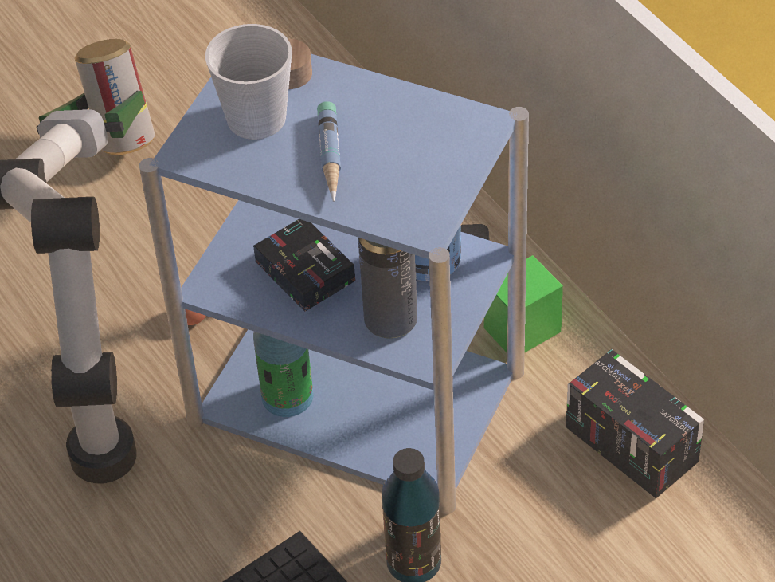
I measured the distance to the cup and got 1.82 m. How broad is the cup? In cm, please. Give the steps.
Distance ≈ 182.0 cm (as stated)
Opposite edges: (213, 81), (288, 81)
Span in the image = 288 − 213 = 75 px
Focal length ≈ 2110 px
True span = distance × span in the image ÷ focal length = 182.0 × 75 ÷ 2110 = 6.5 cm
